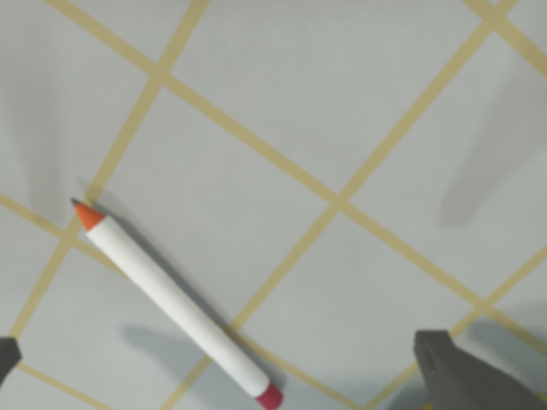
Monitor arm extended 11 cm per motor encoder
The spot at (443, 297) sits 12.7 cm from the camera.
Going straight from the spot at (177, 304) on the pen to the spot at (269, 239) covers 3.3 cm.
